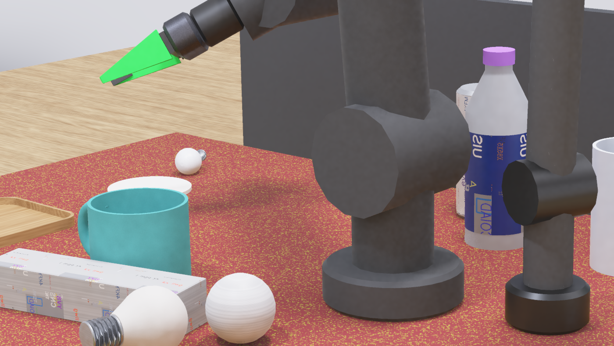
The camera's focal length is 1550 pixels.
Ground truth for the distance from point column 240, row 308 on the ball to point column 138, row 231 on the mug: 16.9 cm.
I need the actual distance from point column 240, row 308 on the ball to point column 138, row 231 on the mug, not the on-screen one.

It comes to 16.9 cm.

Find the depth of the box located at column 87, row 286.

It's 143.5 cm away.

